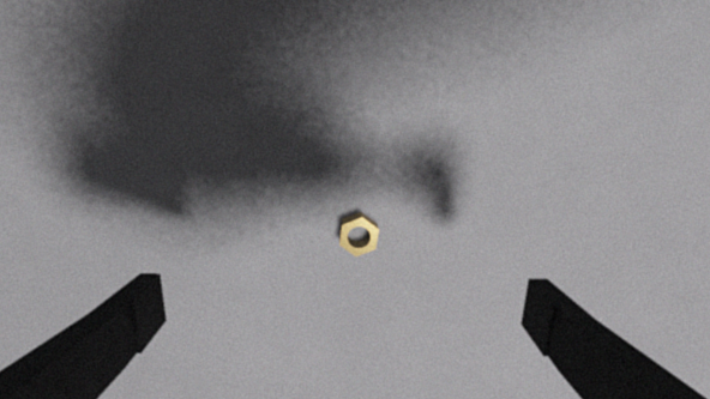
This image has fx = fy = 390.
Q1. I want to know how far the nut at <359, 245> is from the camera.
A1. about 17.5cm

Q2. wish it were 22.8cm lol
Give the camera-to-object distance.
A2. about 17.5cm

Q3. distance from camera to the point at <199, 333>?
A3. about 18.9cm

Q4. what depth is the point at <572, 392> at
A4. about 20.8cm

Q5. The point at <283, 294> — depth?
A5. about 18.6cm

